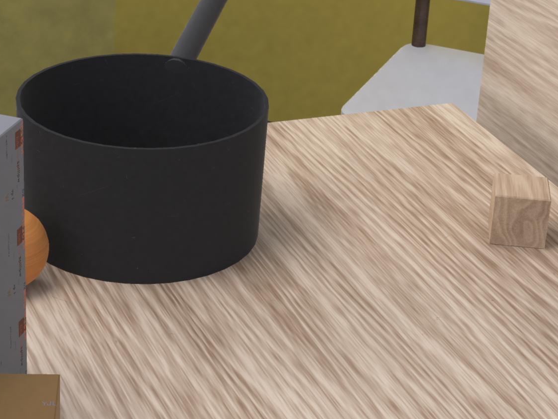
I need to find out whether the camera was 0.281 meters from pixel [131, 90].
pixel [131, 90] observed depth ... 1.373 meters
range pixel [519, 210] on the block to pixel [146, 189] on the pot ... 0.319 meters
